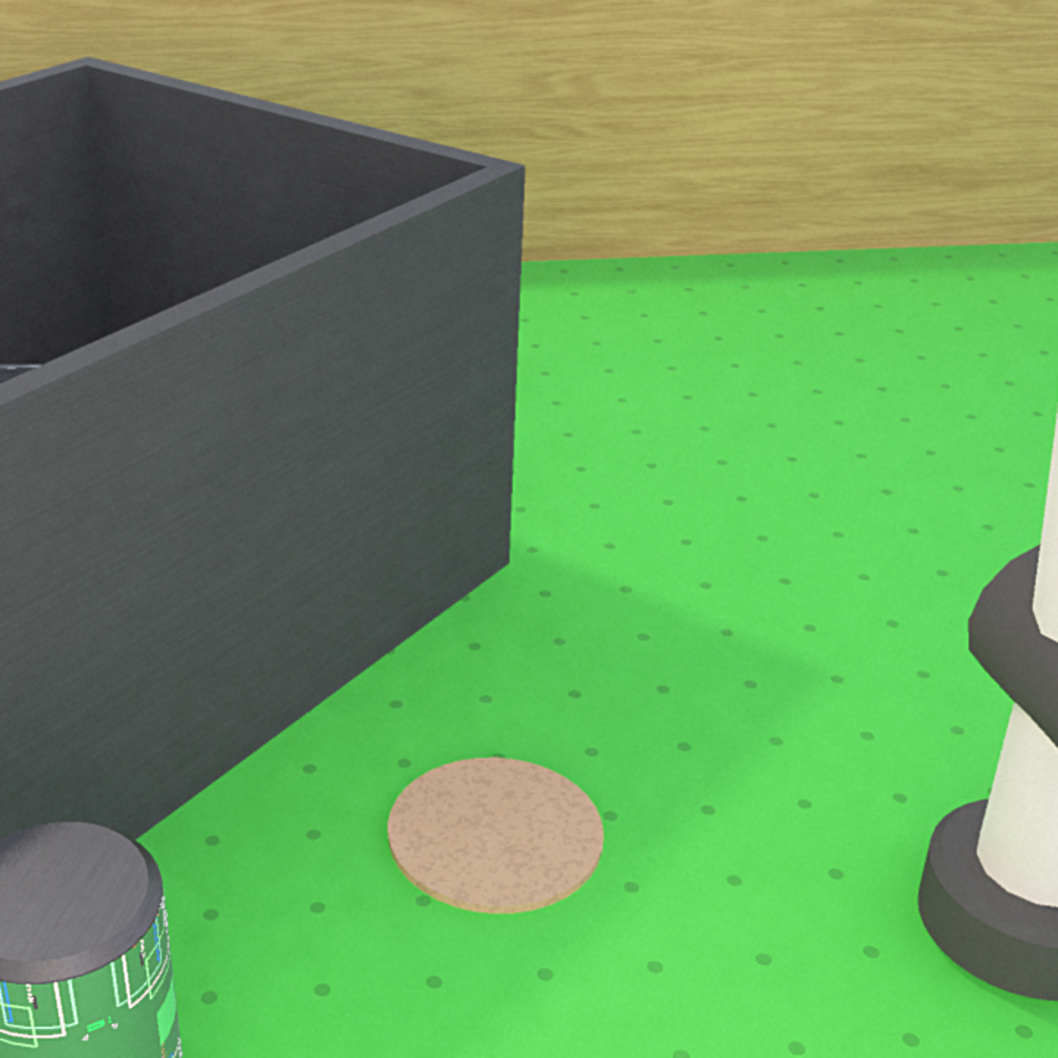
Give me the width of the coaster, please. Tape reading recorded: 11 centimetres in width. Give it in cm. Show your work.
Actual span = 11.0 cm (given)
There's nothing to calculate: the width is 11.0 cm.
